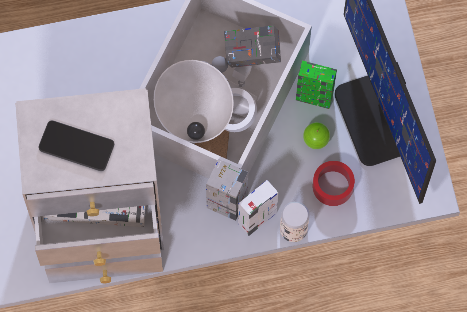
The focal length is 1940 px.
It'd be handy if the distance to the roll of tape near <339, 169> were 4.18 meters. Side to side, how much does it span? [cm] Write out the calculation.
Distance ≈ 461.9 cm
Edges: (313, 179), (353, 187)
Size in the image = √((353 − 313)² + (187 − 179)²) = 41 px
Real size = distance × size in the image ÷ focal length = 461.9 × 41 ÷ 1940 = 9.8 cm
